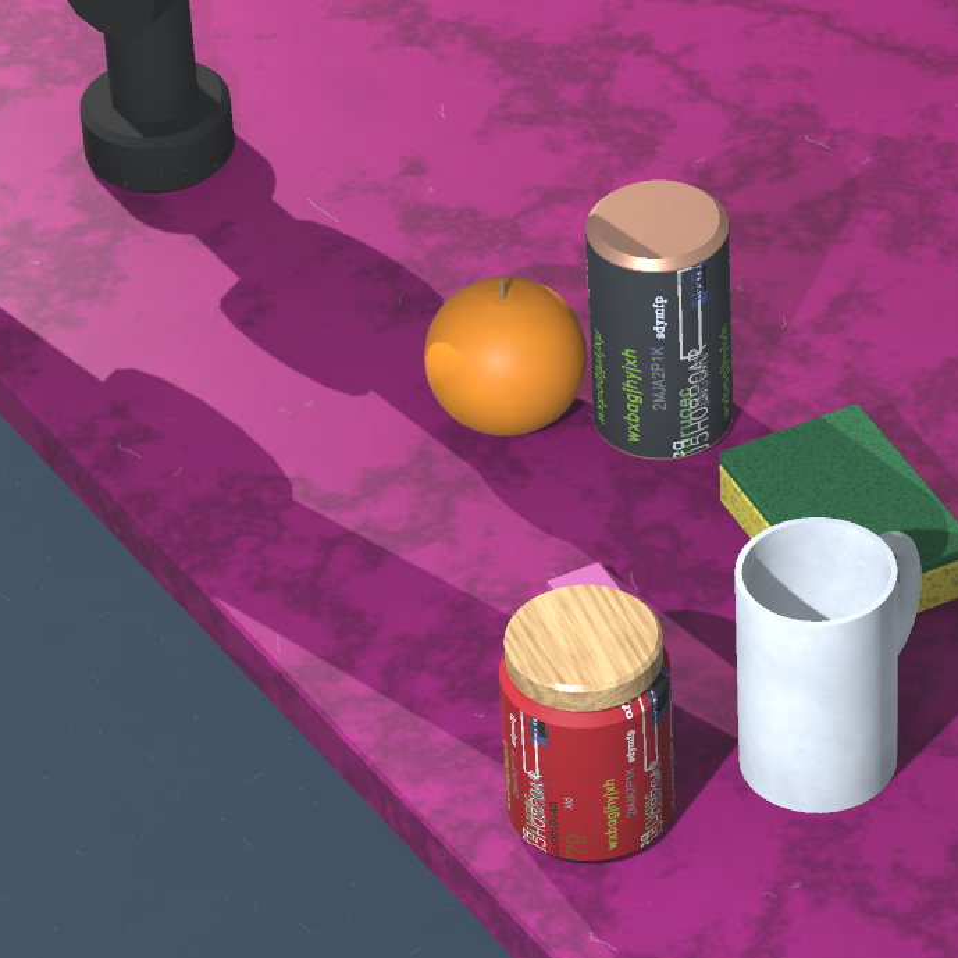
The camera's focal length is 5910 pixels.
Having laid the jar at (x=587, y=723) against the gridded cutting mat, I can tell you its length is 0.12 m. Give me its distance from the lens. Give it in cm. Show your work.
Real size ≈ 12.0 cm (your figure)
Edges: (582, 585), (591, 859)
Apparent size = √((591 − 582)² + (859 − 585)²) = 274 px
Depth = focal length × real size / apparent size = 5910 × 12.0 / 274 = 258.8 cm
